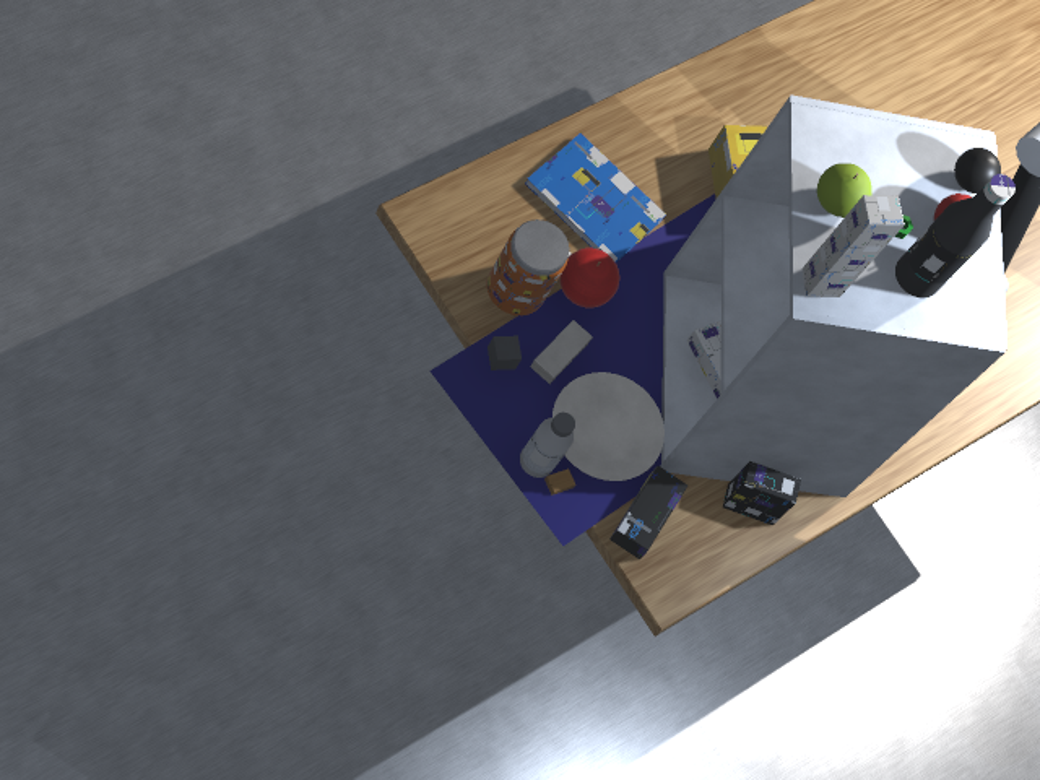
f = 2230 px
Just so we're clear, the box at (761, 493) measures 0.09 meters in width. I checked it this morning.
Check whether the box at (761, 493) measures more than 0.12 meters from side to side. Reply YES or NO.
NO.
